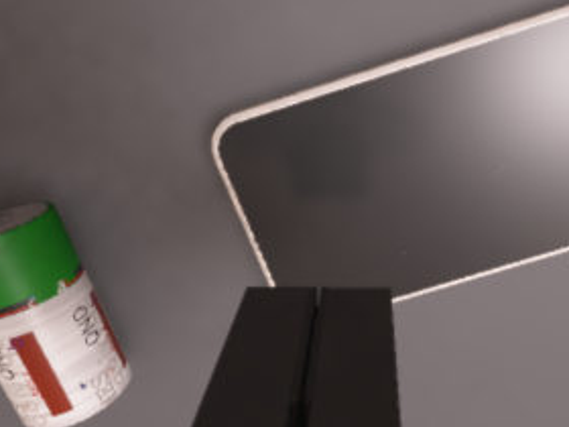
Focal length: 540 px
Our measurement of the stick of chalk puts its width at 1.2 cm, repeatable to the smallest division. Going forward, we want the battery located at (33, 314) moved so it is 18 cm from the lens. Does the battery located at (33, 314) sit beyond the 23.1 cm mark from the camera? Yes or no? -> No.
